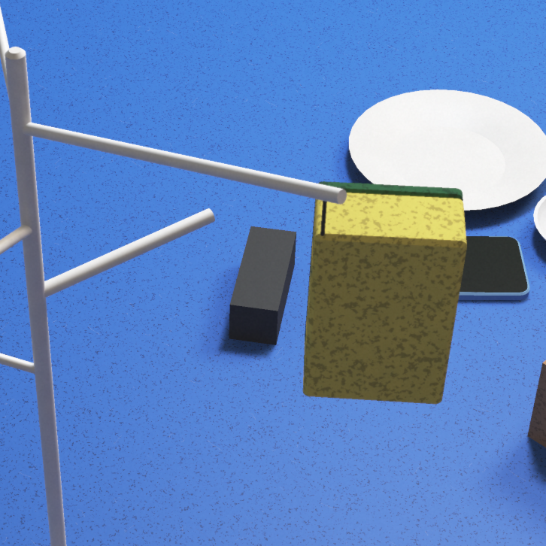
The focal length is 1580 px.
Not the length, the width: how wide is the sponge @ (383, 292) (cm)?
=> approx. 6.2 centimetres
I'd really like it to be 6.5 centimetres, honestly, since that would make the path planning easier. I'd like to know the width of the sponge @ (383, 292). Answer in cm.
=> approx. 6.2 centimetres
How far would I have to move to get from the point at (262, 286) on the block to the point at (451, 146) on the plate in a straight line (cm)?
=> approx. 28.8 centimetres
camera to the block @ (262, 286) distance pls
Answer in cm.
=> approx. 123 centimetres
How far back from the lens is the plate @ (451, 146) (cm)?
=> approx. 141.5 centimetres
